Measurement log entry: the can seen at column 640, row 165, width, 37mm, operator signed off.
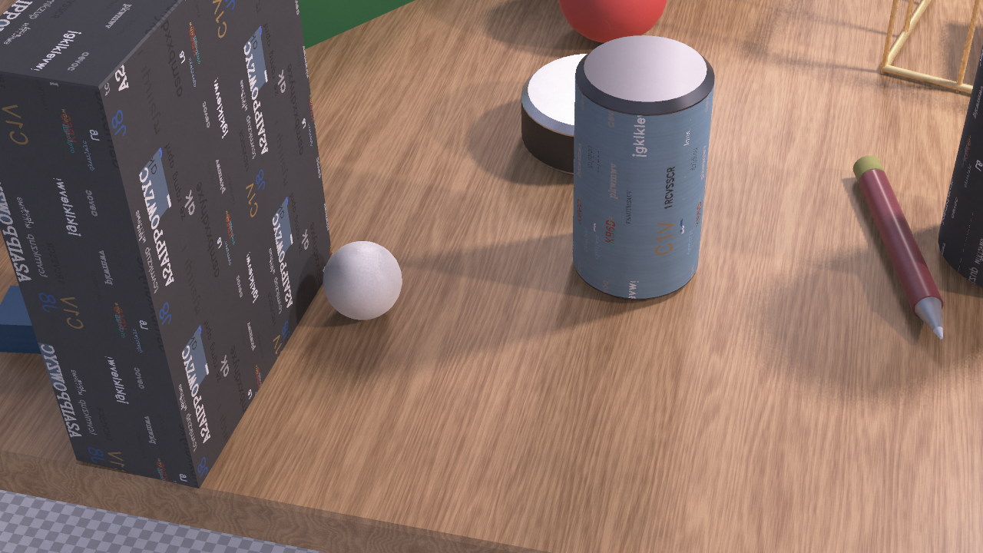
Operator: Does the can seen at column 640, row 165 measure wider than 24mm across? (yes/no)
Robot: yes
